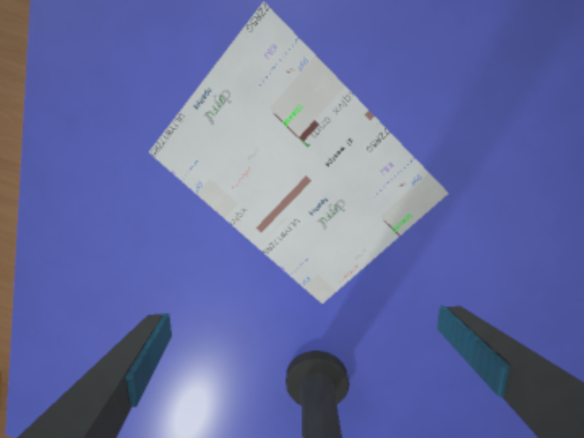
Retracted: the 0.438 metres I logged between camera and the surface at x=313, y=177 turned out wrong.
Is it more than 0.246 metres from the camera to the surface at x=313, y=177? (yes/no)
yes
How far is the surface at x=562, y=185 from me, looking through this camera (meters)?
0.385 metres
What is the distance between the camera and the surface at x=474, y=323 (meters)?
0.091 metres
